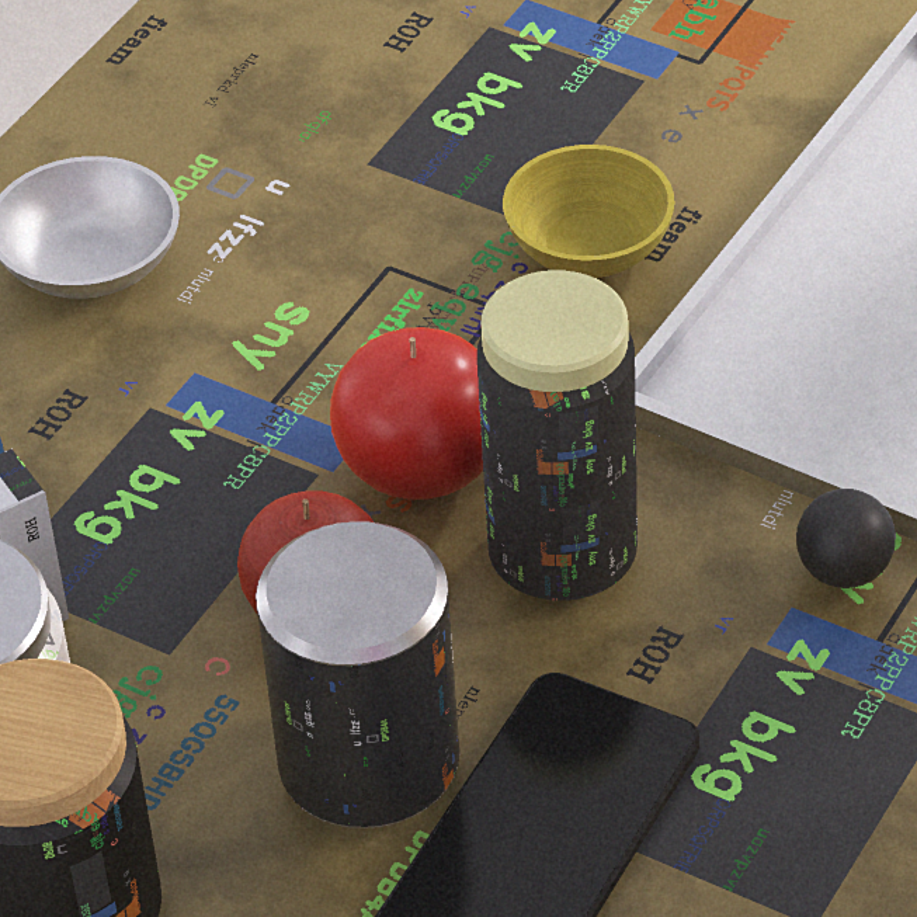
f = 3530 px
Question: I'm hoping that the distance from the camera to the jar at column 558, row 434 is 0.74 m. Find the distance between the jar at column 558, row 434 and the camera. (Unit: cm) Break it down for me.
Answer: True size: about 6.3 cm
Edge pixels: (481, 437), (634, 433)
Size in pixels = sqrt((634 - 481)^2 + (437 - 433)^2) = 153 px
Distance = focal length * true size / size in pixels = 3530 * 6.3 / 153 = 145.4 cm
